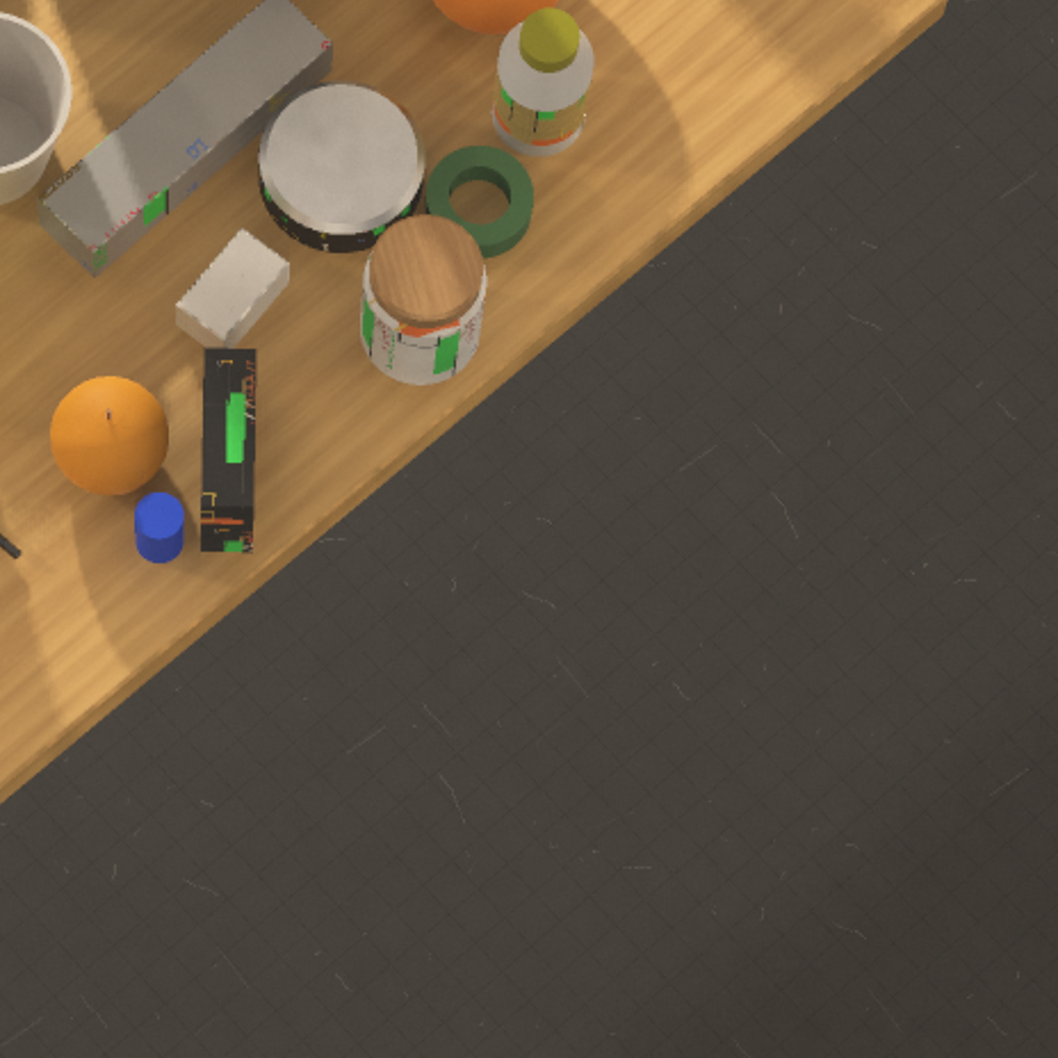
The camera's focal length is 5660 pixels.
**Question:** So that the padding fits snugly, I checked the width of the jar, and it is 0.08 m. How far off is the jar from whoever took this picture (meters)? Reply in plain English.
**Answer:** The range from the camera to the jar is 3.82 m.

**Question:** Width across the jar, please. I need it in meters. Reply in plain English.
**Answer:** The true width of the jar is 0.08 m.

